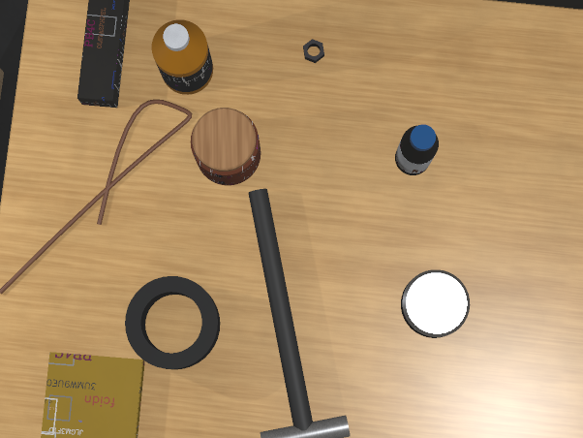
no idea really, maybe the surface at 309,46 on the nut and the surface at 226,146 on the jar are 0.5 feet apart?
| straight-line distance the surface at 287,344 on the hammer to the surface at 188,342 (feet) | 0.4 |
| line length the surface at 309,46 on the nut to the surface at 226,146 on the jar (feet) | 0.7 |
